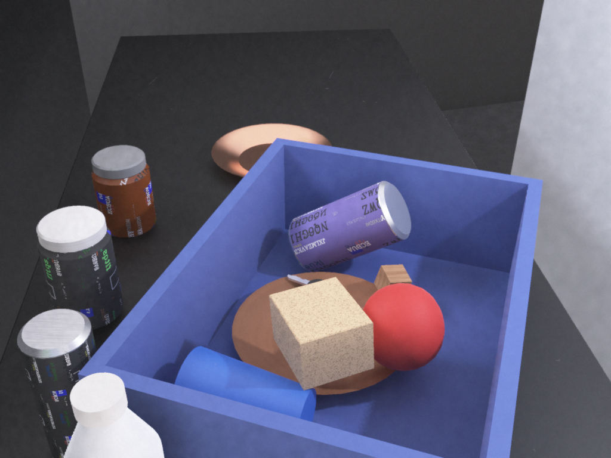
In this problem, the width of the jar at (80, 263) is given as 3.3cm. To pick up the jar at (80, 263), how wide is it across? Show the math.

Actual size = 3.3 cm (given)
No estimate is needed, so the answer is 3.3 cm.
